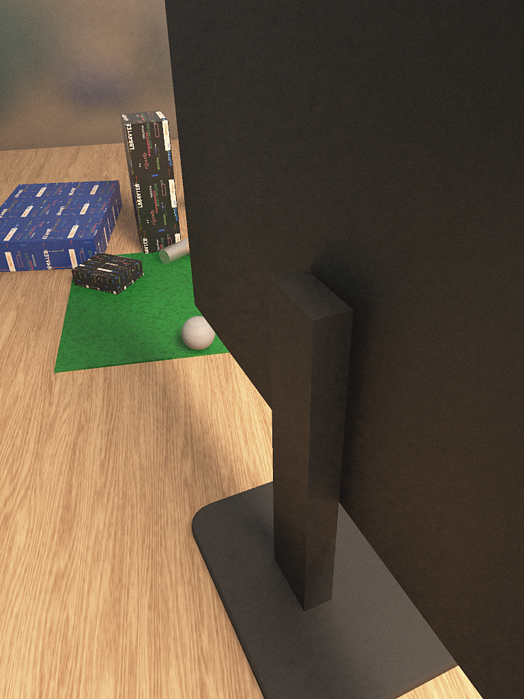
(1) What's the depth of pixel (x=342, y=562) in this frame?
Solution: Approximately 50.4 centimetres.
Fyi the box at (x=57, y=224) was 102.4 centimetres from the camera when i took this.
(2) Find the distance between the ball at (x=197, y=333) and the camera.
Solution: The camera is 76 centimetres from the ball at (x=197, y=333).
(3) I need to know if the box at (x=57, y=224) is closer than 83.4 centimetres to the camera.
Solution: No.
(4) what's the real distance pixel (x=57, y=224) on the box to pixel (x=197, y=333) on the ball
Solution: Straight line: 42.6 centimetres.
